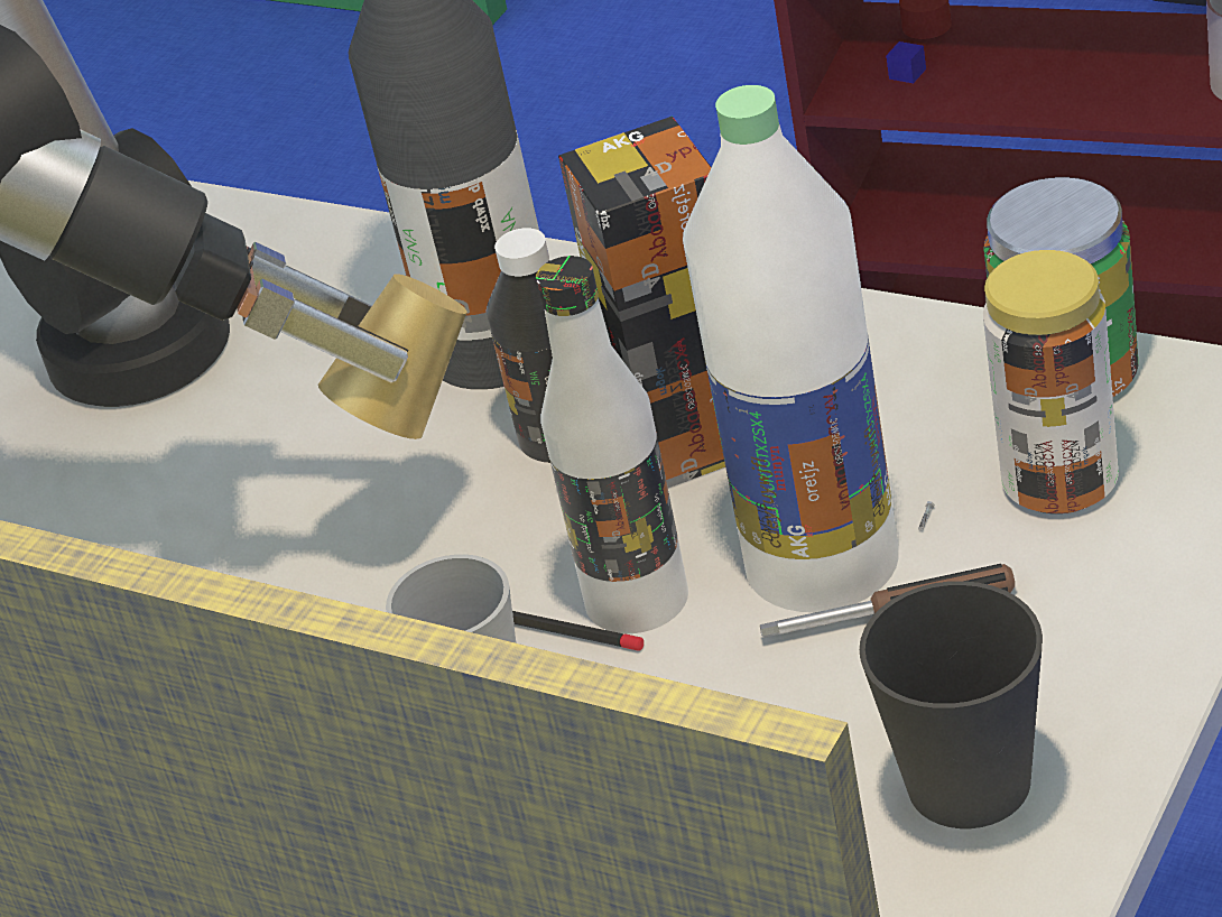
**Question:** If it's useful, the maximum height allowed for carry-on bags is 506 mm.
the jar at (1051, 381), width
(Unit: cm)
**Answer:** 7 centimeters.

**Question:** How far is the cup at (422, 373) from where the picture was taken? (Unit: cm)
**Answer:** 159 centimeters.

